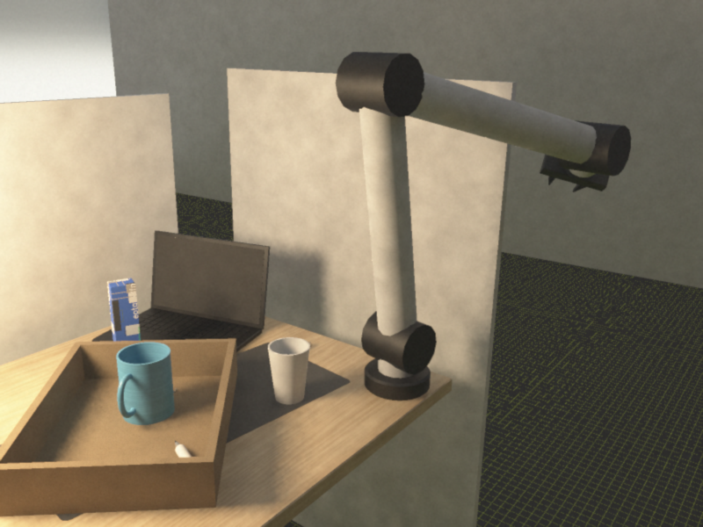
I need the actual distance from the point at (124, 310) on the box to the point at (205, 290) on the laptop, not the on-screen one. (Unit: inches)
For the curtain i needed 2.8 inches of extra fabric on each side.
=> Roughly 10.9 inches
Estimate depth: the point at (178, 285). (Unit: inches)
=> Roughly 61.4 inches
